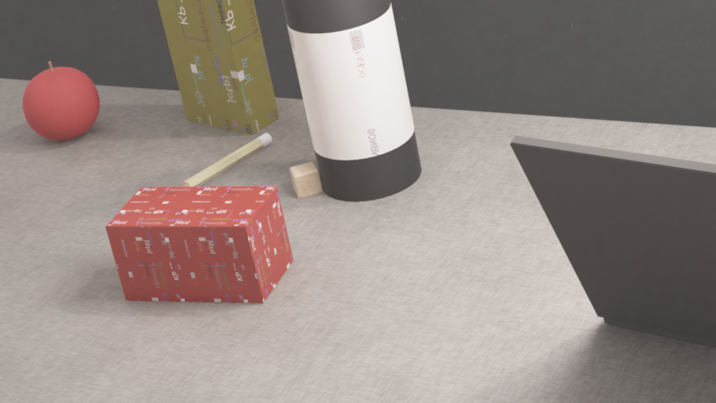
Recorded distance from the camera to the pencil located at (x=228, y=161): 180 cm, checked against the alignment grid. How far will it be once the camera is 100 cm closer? 80 cm
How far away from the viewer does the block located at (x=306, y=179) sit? 170.7 cm
